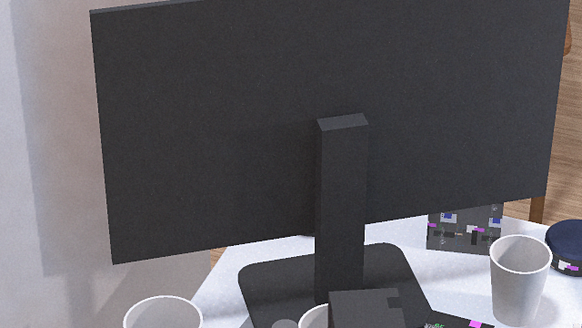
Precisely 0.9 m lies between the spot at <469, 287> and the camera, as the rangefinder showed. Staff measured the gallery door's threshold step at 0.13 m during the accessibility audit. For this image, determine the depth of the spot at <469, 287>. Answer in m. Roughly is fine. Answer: 0.9
